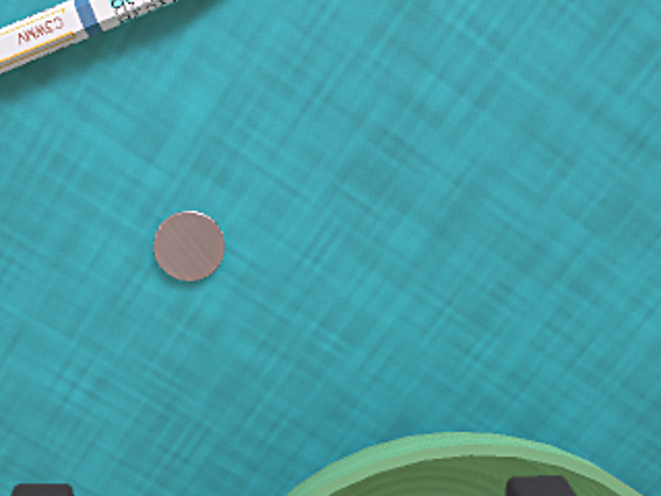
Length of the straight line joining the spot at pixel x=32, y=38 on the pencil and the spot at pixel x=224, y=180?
About 5.9 centimeters apart.
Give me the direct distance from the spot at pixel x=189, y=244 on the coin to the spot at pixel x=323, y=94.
That's roughly 5.2 centimeters.
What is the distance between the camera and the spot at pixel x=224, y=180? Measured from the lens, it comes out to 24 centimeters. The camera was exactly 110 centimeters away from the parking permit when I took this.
24 centimeters.
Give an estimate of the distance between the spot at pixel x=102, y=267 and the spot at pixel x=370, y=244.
Straight line: 7.2 centimeters.
